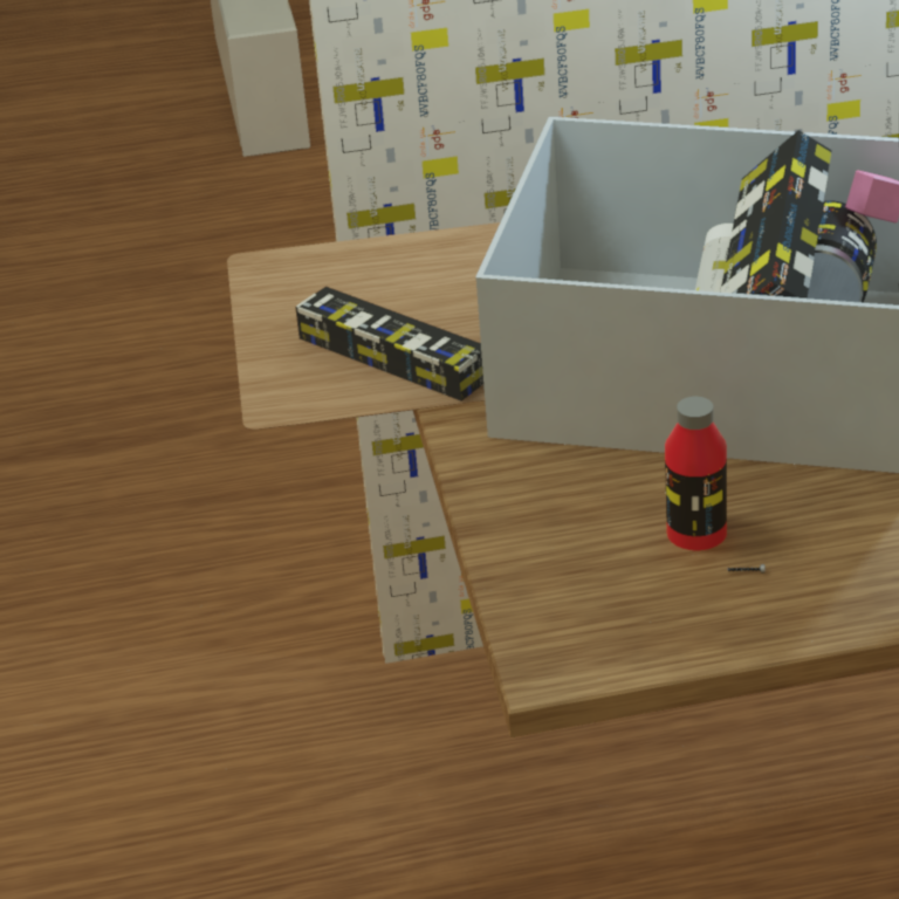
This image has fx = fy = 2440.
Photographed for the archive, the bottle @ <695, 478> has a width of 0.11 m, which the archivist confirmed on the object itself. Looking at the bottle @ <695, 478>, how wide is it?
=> 0.11 m
